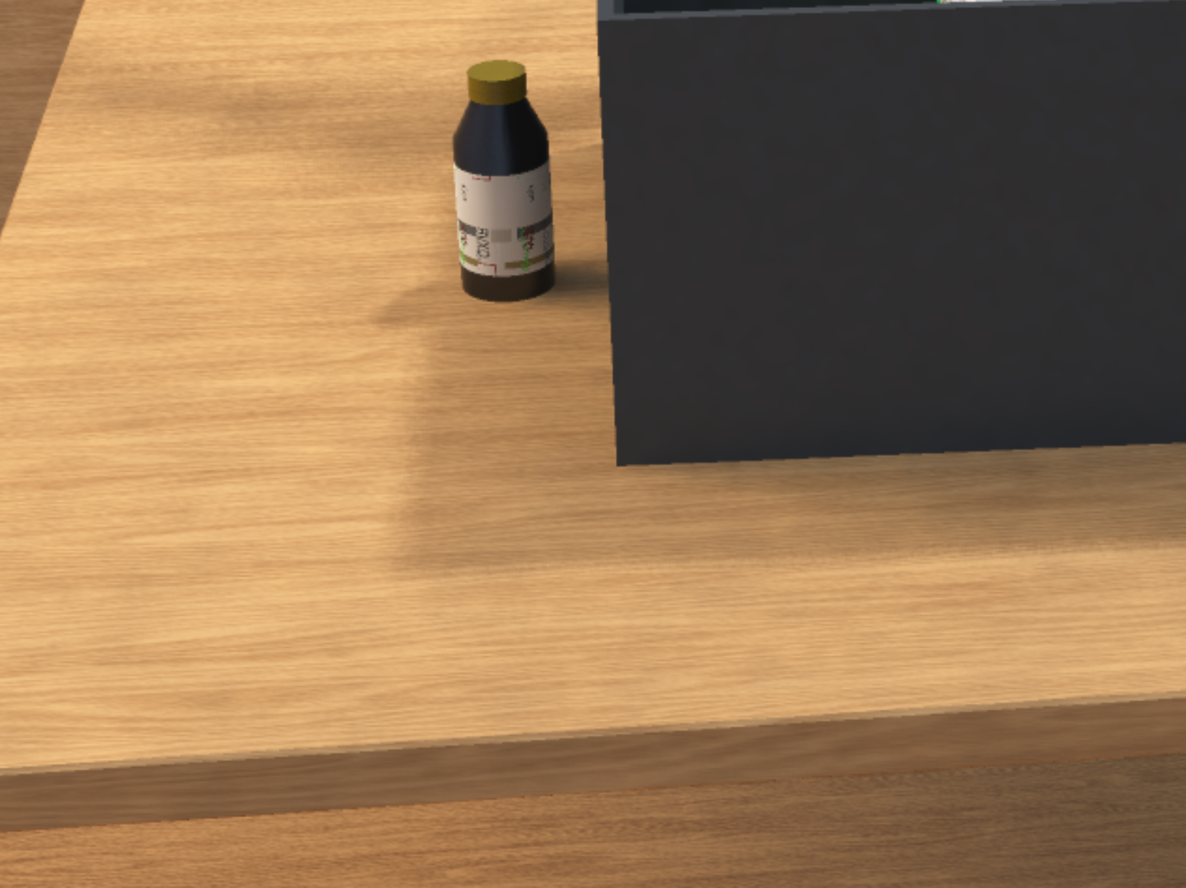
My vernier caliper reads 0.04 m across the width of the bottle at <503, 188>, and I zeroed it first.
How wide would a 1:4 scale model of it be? 0.01 m.
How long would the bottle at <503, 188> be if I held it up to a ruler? 0.1 m.
